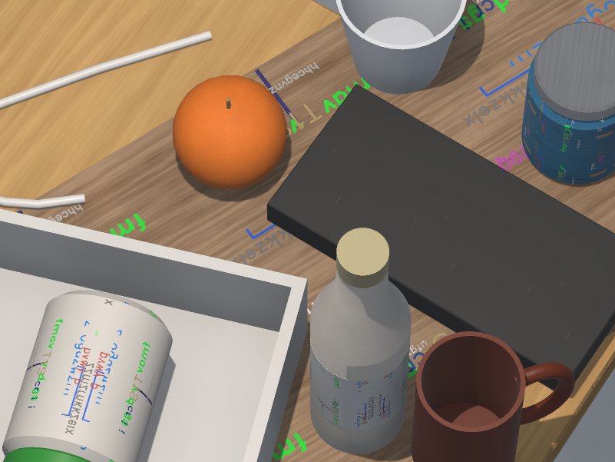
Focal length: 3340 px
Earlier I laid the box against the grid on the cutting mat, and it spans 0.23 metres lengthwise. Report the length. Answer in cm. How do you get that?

Physical size = 23.0 cm (as stated)
So the length is 23.0 cm.
